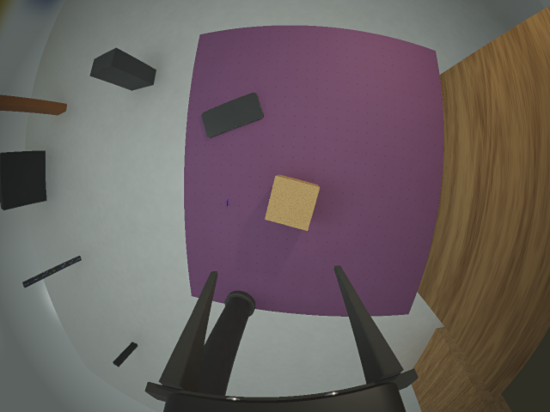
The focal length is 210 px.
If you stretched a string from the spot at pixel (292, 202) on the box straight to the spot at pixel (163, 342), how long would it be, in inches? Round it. It comes to 90 inches.
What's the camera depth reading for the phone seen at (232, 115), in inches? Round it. It's about 19 inches away.
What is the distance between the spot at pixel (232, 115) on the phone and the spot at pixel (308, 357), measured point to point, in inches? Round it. It's about 74 inches.
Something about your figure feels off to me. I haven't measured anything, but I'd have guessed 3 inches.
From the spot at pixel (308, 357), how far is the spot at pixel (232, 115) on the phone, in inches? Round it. Around 74 inches, point to point.
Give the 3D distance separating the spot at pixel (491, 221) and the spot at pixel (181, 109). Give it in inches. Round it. My estimate is 66 inches.
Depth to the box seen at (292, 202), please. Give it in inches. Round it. 17 inches or so.
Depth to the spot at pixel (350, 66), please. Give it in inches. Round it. Estimated at 17 inches.
